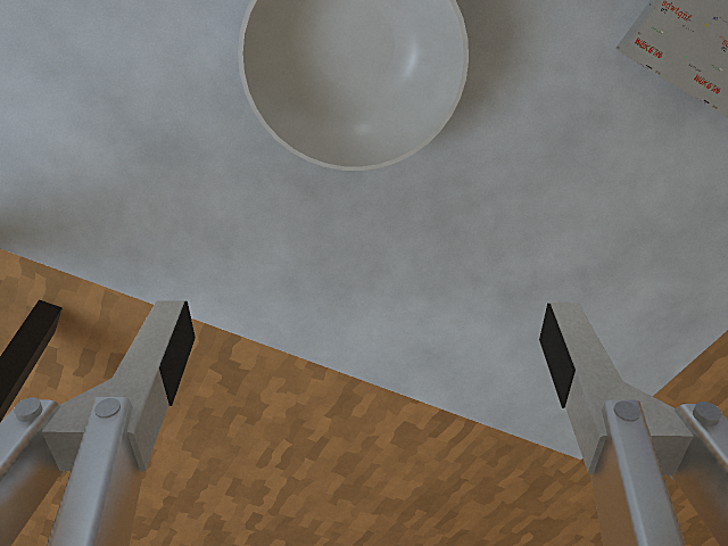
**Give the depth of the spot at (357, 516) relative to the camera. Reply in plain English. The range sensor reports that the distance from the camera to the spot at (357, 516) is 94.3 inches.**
Measured from the camera, the spot at (357, 516) is 94.3 inches away.

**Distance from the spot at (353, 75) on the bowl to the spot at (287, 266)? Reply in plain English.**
As the crow flies, the spot at (353, 75) on the bowl to the spot at (287, 266) is 8.4 inches.

